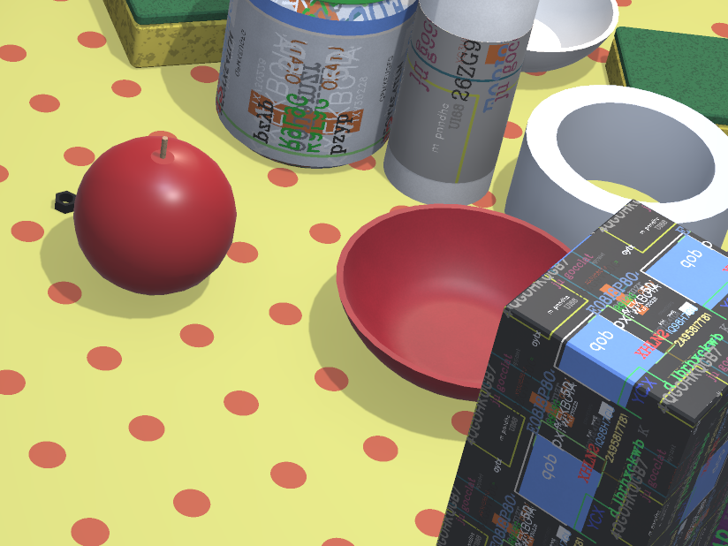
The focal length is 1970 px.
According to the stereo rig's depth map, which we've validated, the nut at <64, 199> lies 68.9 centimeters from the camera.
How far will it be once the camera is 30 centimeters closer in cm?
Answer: 38.9 centimeters
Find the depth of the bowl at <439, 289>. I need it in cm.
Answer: 68.2 centimeters
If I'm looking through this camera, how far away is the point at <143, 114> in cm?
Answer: 73.6 centimeters
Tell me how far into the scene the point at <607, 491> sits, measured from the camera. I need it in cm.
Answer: 47.1 centimeters
